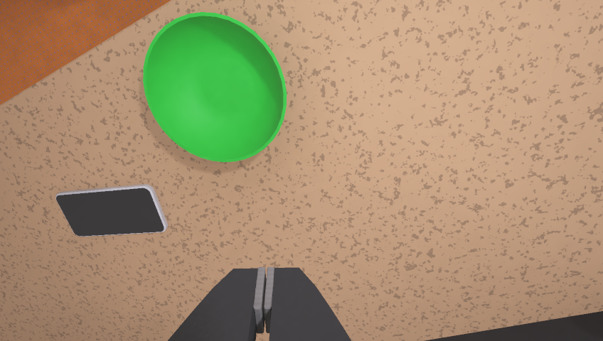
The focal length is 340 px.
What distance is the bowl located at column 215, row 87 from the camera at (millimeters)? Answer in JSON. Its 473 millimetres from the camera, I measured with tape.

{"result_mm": 473}

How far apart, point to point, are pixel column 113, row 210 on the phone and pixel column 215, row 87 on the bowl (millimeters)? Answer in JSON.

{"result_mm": 306}

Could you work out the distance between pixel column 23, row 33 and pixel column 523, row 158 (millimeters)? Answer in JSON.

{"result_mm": 2259}

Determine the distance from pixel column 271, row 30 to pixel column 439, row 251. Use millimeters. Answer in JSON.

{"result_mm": 419}

